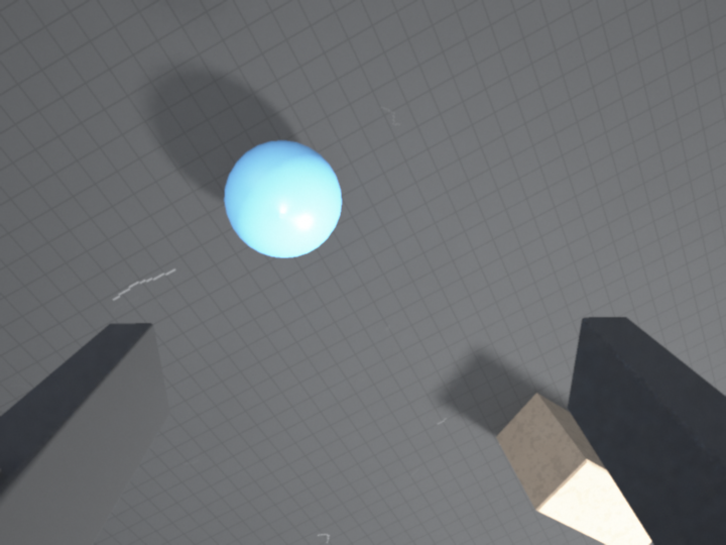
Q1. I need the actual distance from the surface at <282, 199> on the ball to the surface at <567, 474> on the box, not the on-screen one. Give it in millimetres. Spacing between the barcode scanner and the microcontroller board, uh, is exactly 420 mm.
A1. My estimate is 163 mm.

